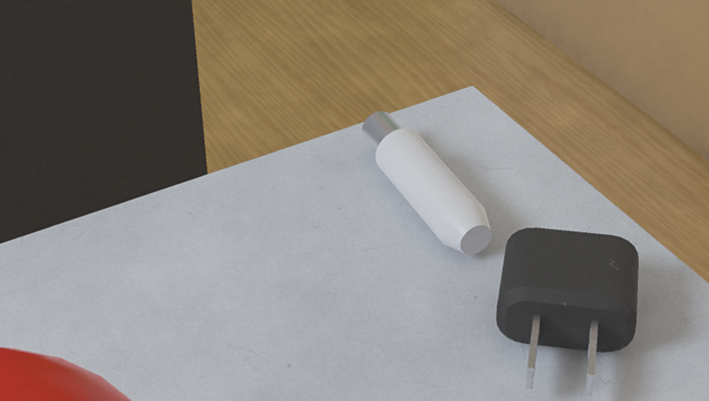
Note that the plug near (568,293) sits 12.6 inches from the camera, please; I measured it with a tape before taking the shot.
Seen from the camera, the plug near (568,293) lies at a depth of 12.6 inches.
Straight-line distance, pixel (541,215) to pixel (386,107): 52.2 inches.
